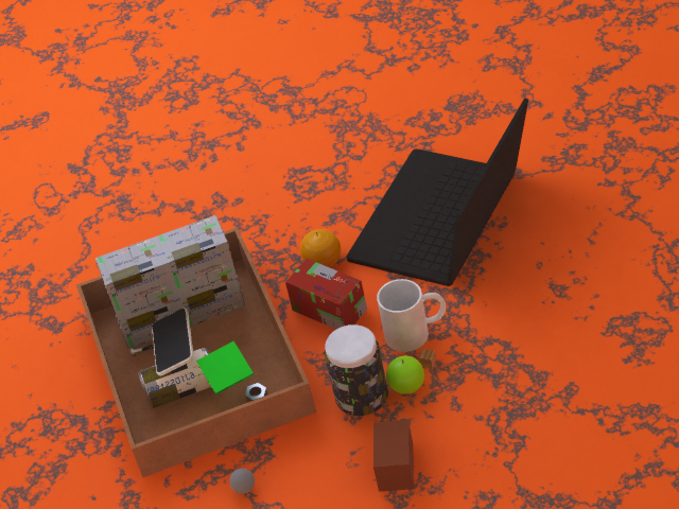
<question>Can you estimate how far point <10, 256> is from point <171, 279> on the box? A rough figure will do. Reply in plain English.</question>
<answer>About 45 centimetres.</answer>
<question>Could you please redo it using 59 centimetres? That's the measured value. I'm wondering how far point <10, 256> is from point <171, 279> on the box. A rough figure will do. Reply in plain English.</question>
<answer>It comes to 59 centimetres.</answer>
